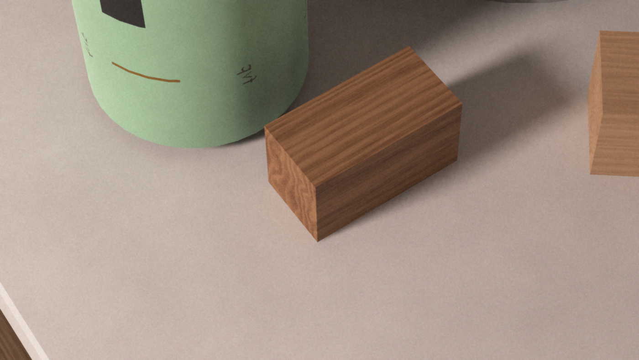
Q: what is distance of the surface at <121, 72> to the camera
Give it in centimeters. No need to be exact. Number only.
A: 59
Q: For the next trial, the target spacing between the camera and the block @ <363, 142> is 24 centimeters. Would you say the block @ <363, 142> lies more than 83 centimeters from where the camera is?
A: No
